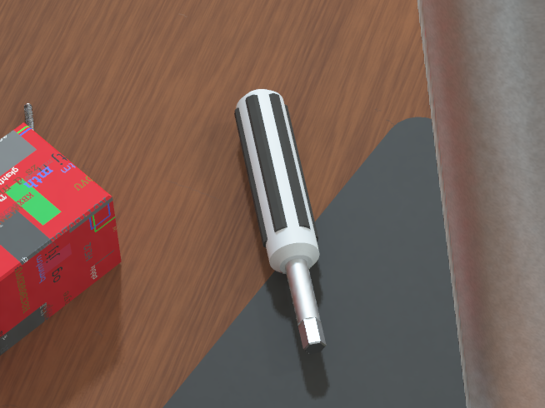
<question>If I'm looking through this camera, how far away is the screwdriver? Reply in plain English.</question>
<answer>About 807 millimeters from the camera.</answer>
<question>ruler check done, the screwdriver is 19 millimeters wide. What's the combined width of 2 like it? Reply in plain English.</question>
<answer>It works out to 38 millimeters.</answer>
